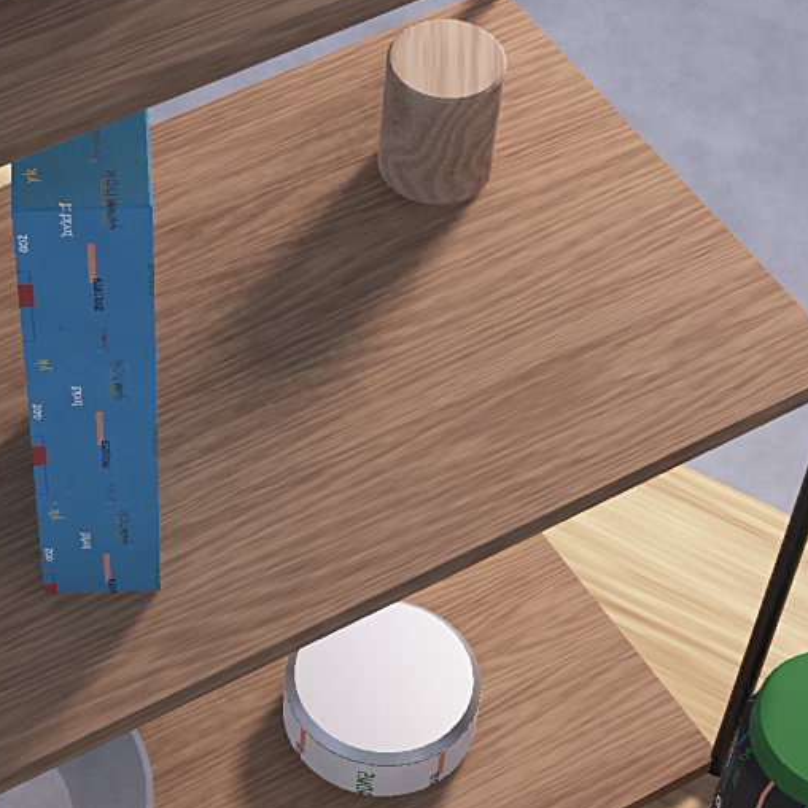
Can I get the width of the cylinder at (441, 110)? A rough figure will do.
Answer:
0.04 metres
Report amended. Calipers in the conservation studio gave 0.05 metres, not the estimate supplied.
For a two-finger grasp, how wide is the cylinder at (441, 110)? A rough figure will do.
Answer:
0.05 metres
